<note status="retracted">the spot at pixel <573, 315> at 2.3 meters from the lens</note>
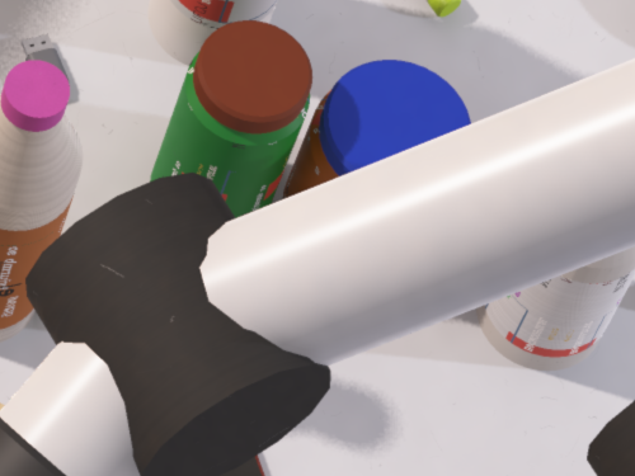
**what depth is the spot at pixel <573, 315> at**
2.57 meters.

